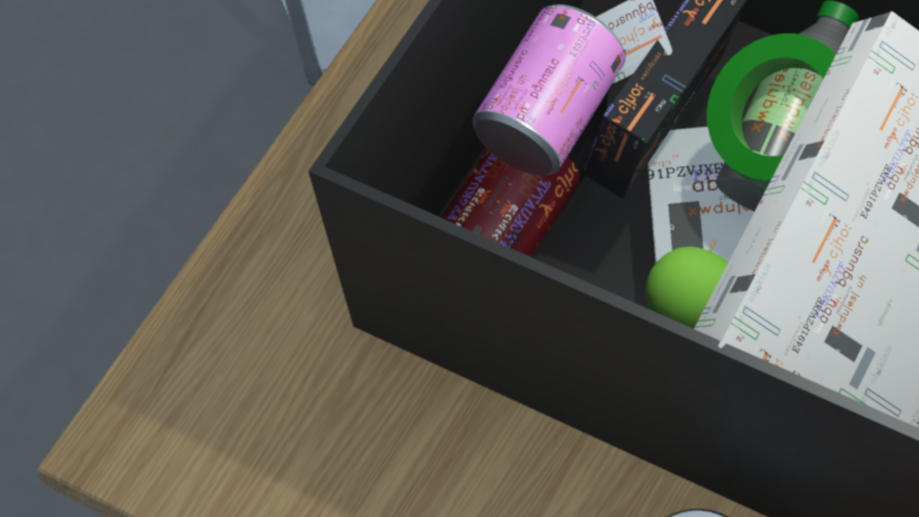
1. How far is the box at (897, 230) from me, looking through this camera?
Roughly 2 m.
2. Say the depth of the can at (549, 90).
Around 2.09 m.
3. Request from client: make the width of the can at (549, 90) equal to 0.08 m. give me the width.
0.07 m or so.
